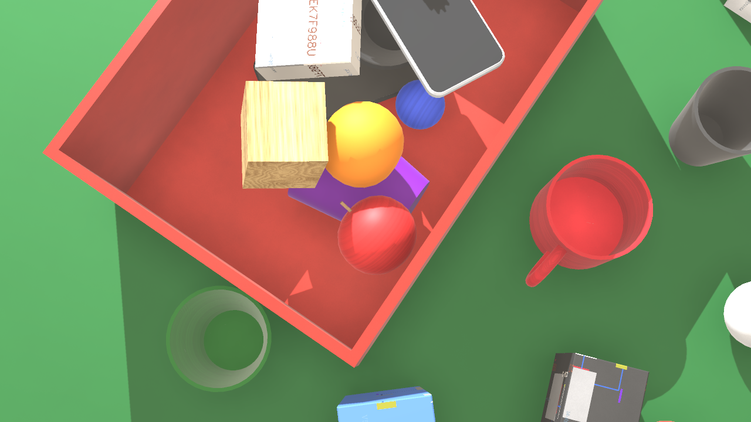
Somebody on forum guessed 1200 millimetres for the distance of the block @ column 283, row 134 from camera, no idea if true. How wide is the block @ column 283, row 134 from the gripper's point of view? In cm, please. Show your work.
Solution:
Depth ~ 62.0 cm
Opposite edges: (241, 134), (326, 133)
Size in the image = sqrt((326 - 241)**2 + (134 - 133)**2) = 85 px
Focal length ~ 890 px
Real size = depth * size in the image / focal length = 62.0 * 85 / 890 = 5.9 cm
